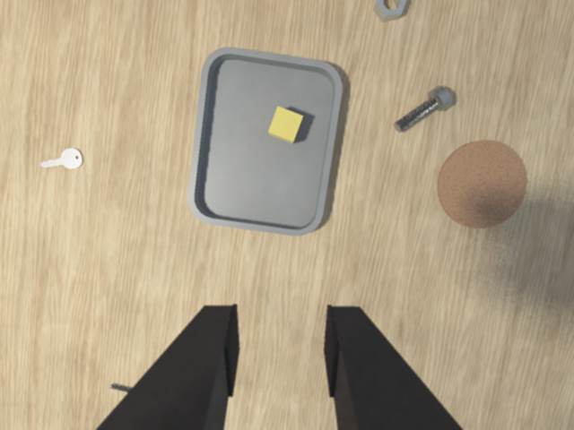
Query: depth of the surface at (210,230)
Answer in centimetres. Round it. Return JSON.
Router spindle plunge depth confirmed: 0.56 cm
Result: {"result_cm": 37}
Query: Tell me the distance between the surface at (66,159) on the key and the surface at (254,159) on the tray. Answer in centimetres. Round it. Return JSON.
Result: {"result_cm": 19}
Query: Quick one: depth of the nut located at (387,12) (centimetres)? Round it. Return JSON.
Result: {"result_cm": 33}
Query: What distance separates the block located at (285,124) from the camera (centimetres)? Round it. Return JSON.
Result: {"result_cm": 33}
